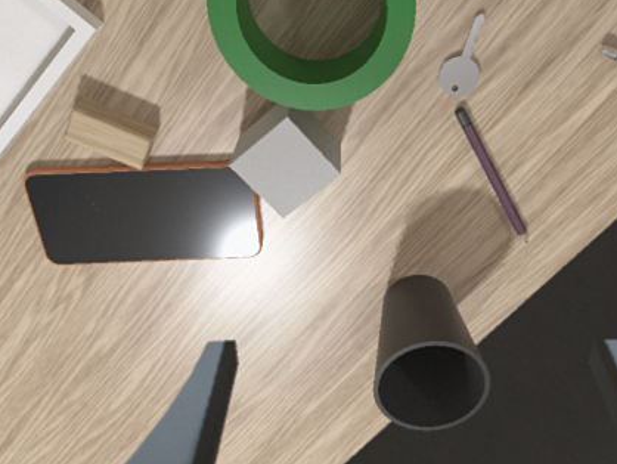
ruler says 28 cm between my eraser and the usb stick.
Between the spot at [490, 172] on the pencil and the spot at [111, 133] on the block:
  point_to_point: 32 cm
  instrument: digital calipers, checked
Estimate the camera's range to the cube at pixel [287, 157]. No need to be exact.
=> 52 cm
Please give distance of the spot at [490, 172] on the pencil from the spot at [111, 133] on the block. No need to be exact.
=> 32 cm
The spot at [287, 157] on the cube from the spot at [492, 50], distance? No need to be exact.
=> 19 cm
